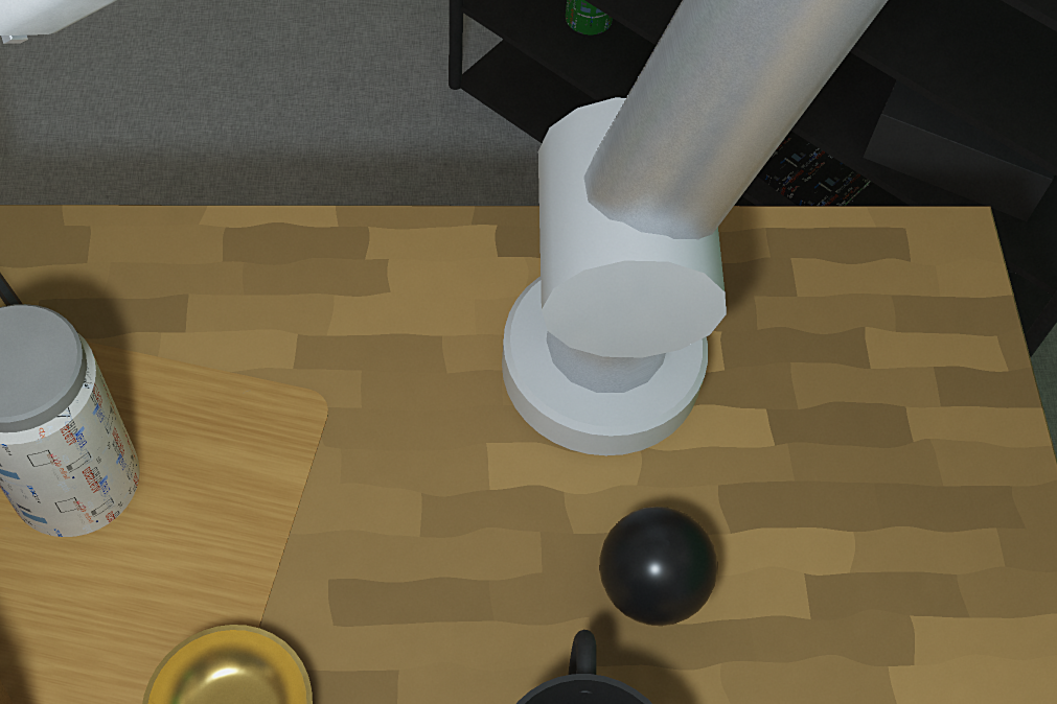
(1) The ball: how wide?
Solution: Measured across, the ball comes to 6.4 cm.
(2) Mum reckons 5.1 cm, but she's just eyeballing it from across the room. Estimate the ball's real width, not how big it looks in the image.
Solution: The width of the ball is 6.4 cm.
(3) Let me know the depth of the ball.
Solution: The camera is separated from the ball by 74 cm.
